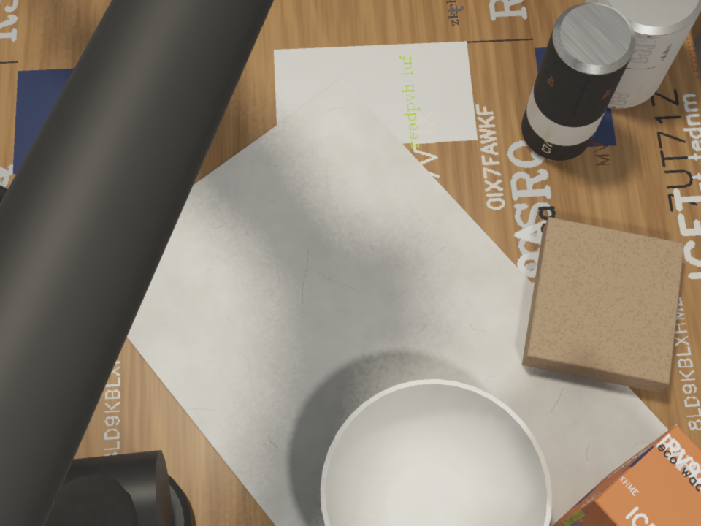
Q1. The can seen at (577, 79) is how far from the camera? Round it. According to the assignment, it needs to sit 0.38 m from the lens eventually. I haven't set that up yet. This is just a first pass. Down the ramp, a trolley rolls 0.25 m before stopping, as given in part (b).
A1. 0.71 m

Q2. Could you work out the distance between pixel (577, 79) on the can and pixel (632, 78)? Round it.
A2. 0.1 m

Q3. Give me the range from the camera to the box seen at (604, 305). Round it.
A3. 0.75 m

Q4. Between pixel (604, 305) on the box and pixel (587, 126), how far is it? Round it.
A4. 0.12 m

